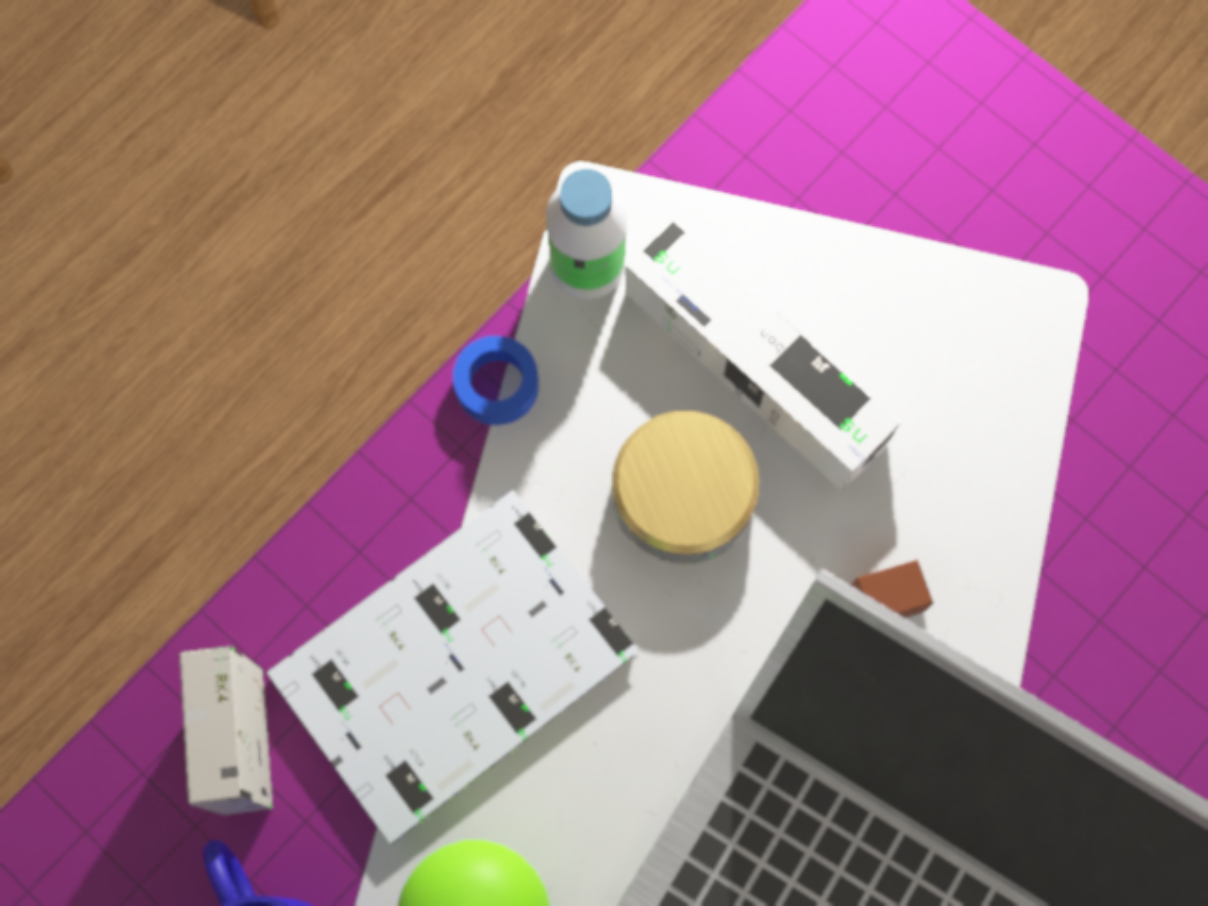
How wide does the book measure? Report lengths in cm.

That'd be about 12 cm.

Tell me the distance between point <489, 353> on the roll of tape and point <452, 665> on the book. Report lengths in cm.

About 18.8 cm apart.

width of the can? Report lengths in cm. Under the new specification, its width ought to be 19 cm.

It measures about 8.3 cm.

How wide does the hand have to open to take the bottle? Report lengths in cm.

It measures about 4.4 cm.

